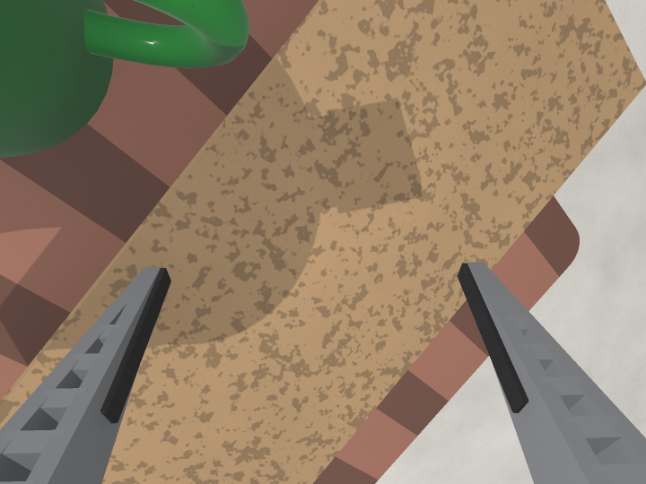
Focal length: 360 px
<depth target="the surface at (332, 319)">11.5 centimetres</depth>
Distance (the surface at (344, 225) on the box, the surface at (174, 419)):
7.8 centimetres.
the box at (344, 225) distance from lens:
10.7 centimetres.
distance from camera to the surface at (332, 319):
11.5 centimetres.
